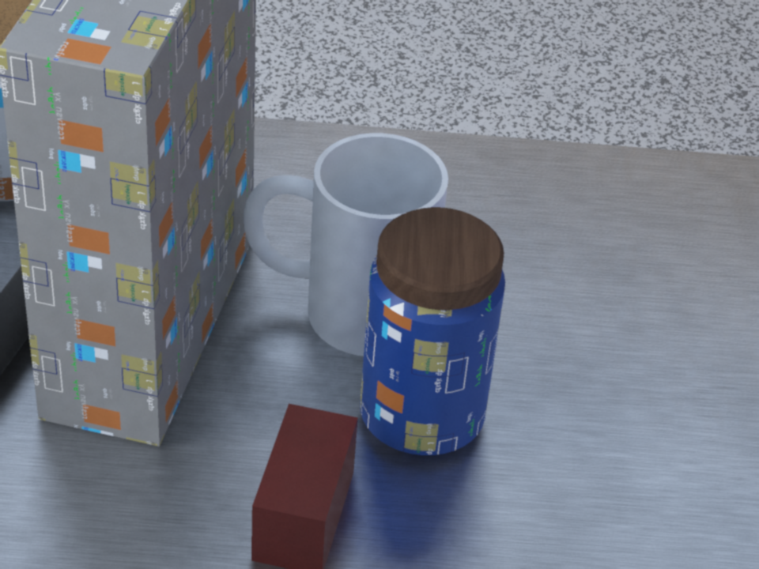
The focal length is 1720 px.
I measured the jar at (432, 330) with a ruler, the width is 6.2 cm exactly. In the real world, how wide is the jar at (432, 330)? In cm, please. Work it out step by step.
Real span = 6.2 cm (your figure)
No estimate is needed, so the answer is 6.2 cm.
